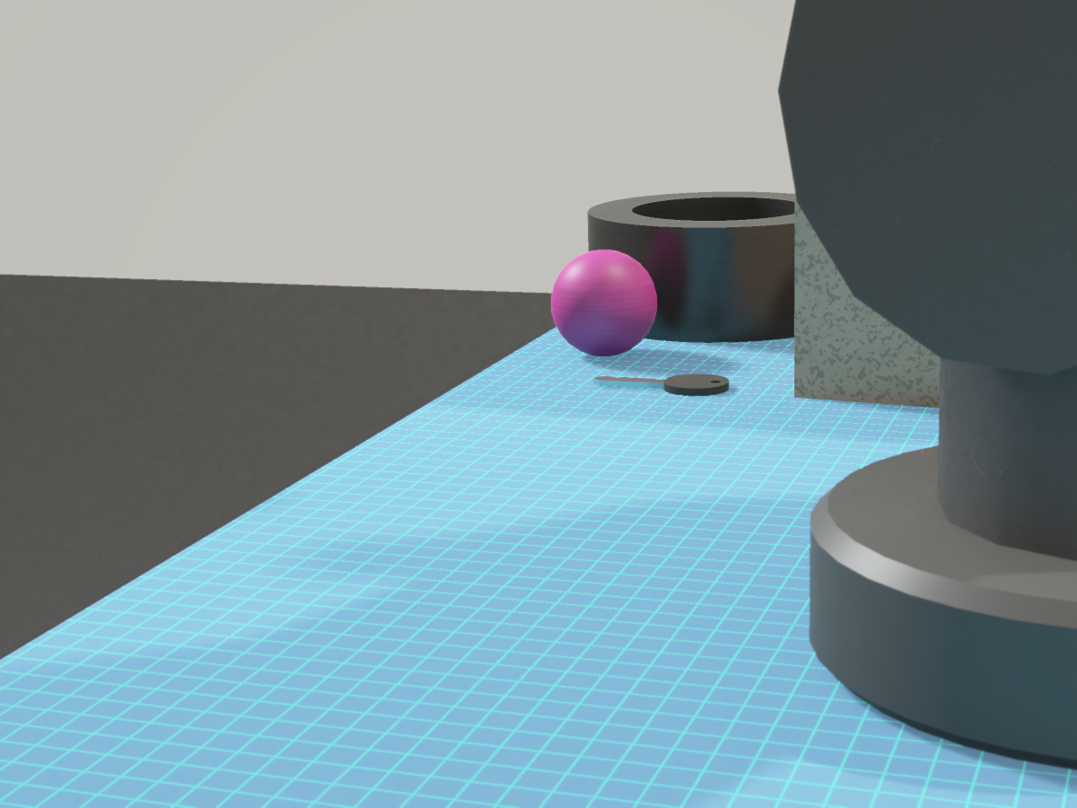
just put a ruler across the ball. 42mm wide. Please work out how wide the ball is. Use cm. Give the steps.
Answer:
True span ≈ 4.2 cm (from the question)
No estimate is needed, so the answer is 4.2 cm.
